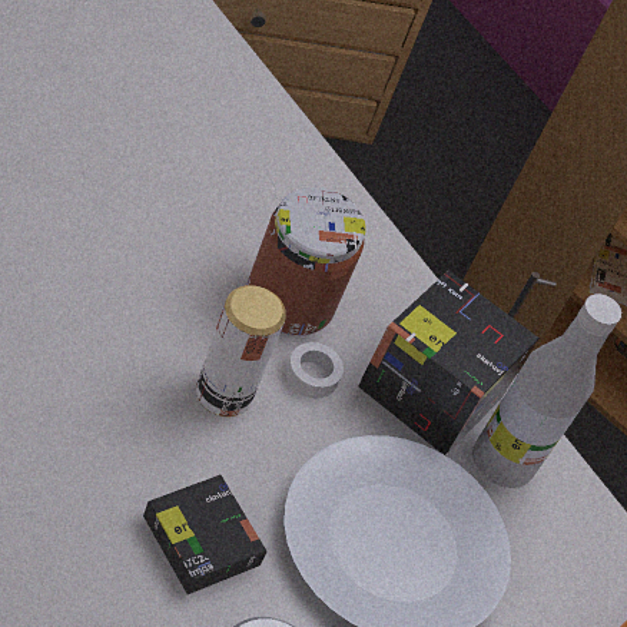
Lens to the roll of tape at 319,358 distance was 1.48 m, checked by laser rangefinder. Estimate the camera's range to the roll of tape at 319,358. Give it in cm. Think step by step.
Depth = 148.0 cm (your figure)
No estimate is needed, so the answer is 148.0 cm.
